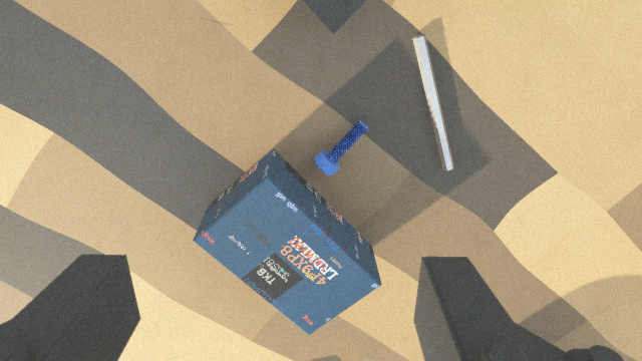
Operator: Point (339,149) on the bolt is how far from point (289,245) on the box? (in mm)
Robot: 47 mm
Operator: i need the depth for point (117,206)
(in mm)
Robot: 202 mm
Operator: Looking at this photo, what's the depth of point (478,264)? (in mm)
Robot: 224 mm
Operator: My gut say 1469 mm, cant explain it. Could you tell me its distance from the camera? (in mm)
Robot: 224 mm
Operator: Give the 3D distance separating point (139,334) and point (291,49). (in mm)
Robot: 181 mm
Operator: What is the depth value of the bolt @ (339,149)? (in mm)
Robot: 185 mm
